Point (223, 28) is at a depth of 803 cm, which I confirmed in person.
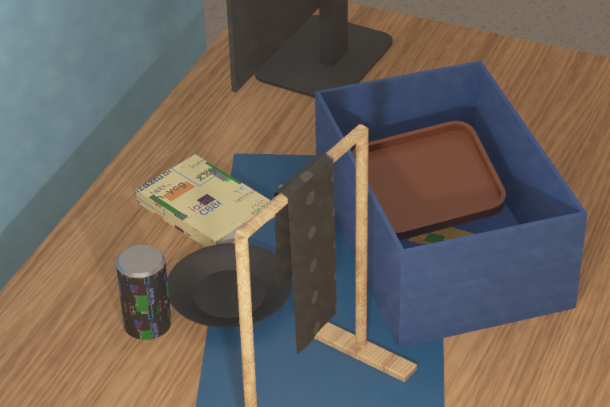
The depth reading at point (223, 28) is 803 cm.
